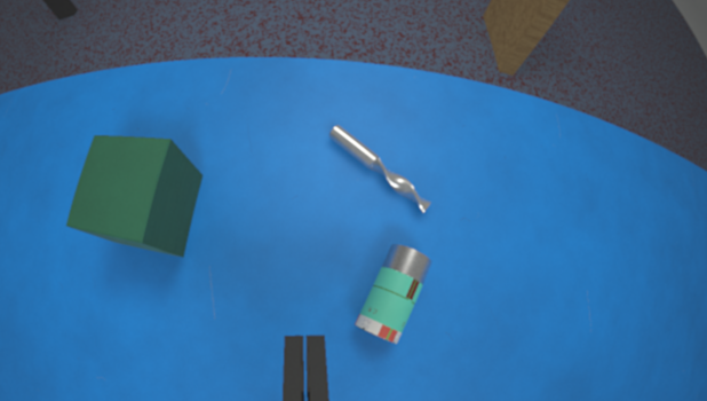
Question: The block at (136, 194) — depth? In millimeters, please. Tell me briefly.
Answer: Roughly 136 millimeters.

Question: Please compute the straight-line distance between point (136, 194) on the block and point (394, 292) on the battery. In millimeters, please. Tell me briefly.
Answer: Roughly 141 millimeters.

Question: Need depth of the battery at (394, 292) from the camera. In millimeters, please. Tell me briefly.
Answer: Approximately 165 millimeters.

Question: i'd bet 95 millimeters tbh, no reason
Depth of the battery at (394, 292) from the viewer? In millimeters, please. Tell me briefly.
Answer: Around 165 millimeters.

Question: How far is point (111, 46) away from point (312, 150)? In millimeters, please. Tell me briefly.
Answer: My estimate is 1623 millimeters.

